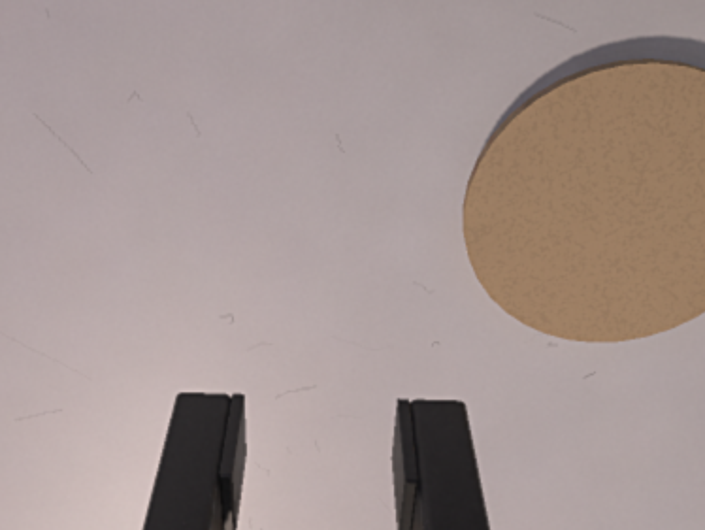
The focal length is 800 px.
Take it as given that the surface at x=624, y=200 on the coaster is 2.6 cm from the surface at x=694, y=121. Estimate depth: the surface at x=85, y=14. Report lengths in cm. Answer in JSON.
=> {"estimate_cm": 19.5}
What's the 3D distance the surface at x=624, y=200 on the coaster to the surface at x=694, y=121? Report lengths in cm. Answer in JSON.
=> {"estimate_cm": 2.6}
